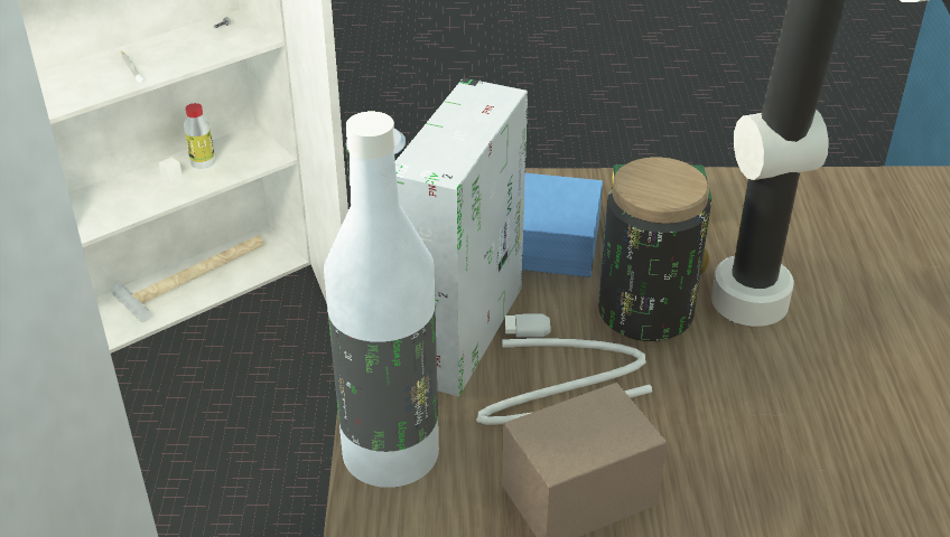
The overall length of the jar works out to 15.8 centimetres.
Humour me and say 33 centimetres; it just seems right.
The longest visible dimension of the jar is 15.8 centimetres.
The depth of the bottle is 79.6 centimetres.
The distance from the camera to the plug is 103 centimetres.
